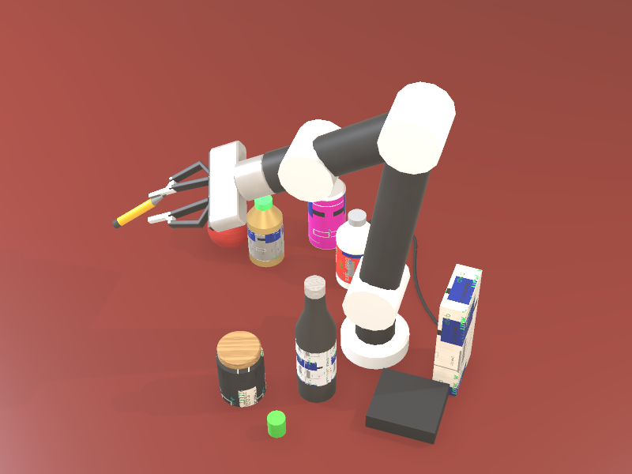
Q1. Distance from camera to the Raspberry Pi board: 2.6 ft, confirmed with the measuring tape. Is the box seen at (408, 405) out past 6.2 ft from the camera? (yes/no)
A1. no

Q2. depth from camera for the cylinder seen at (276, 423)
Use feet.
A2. 4.9 ft

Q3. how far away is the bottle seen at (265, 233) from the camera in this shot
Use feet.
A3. 5.6 ft

